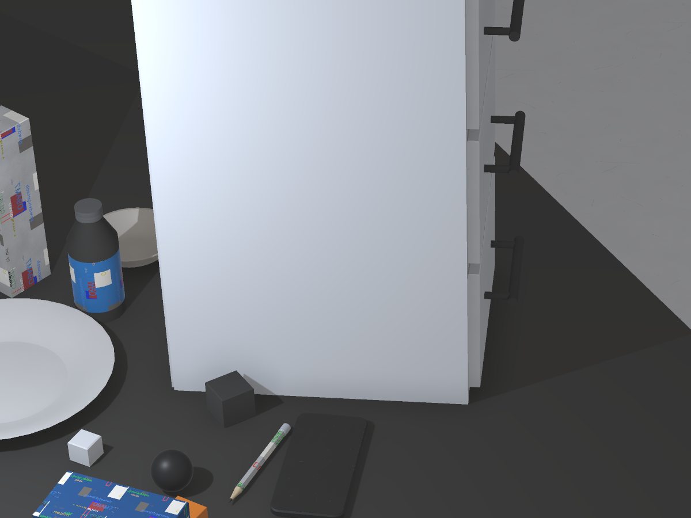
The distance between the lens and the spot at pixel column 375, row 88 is 6.9 feet.
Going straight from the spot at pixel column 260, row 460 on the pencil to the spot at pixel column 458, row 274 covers 0.9 feet.
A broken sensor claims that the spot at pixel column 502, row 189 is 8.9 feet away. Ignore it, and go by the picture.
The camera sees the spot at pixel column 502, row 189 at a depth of 8.7 feet.
